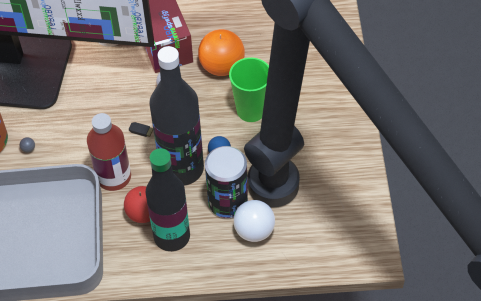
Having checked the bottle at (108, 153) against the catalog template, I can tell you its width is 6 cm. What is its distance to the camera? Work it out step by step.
Actual span = 6.0 cm (as stated)
Edge pixels: (90, 156), (126, 147)
Apparent span = sqrt((126 - 90)^2 + (156 - 147)^2) = 37 px
Focal length: about 1020 px
Depth = focal length * actual span / apparent span = 1020 * 6.0 / 37 = 165.4 cm
